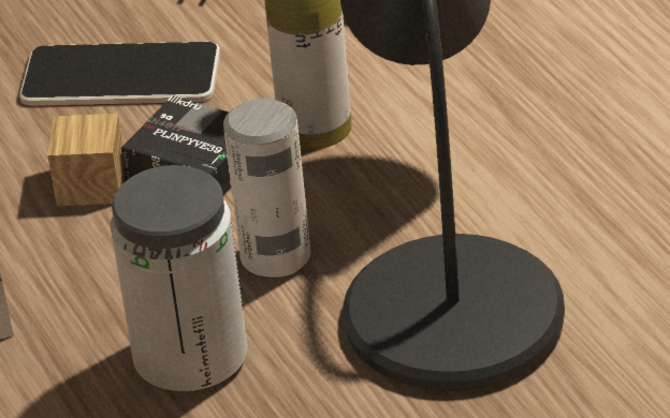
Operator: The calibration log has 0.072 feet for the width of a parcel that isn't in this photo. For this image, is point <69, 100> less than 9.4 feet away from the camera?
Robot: yes
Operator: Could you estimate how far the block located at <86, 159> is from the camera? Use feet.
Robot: 6.1 feet
